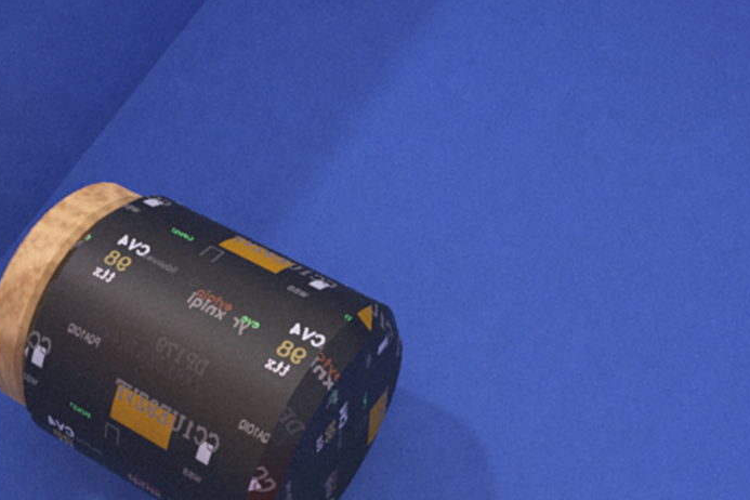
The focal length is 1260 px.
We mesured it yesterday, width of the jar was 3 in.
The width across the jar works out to 3 in.
